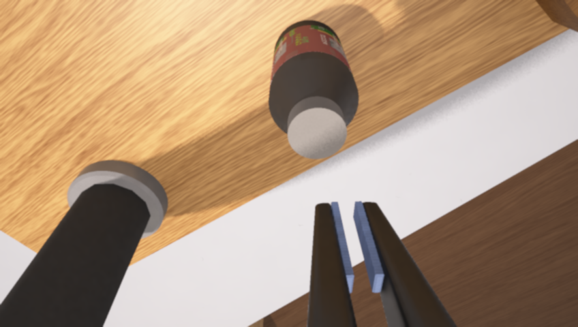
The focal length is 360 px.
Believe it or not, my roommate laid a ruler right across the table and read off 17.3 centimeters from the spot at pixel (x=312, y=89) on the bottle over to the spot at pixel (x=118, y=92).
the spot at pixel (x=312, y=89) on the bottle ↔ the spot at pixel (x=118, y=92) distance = 17.3 centimeters
